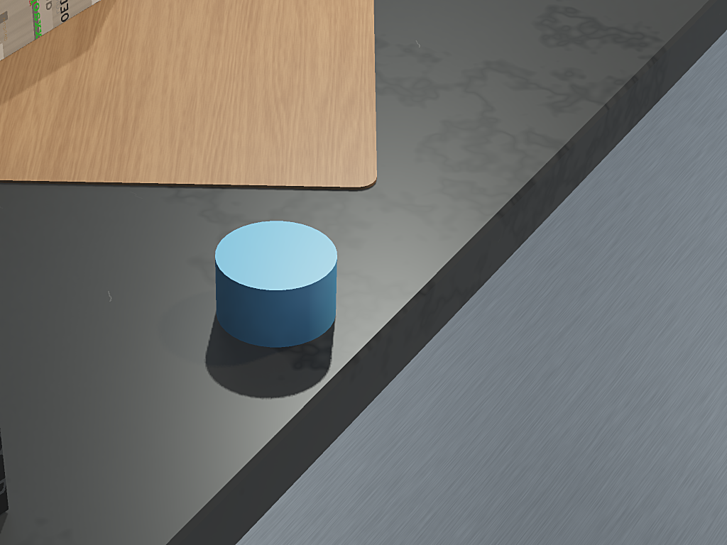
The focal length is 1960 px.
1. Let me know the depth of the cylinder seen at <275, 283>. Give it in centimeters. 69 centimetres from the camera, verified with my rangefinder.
69 centimetres.
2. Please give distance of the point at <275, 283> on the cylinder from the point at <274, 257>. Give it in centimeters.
Around 1.6 centimetres.
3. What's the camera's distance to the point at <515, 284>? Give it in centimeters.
Around 203.2 centimetres.
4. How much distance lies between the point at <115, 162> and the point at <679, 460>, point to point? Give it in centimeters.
Around 110.5 centimetres.
